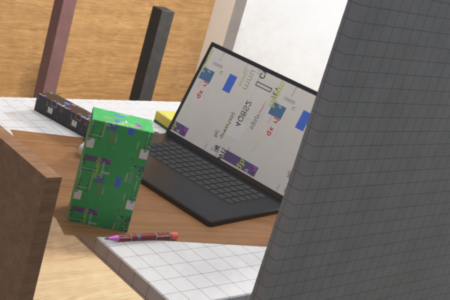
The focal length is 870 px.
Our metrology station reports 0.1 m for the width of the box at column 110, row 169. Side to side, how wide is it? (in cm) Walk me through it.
Physical size = 10.0 cm (your figure)
So the width is 10.0 cm.
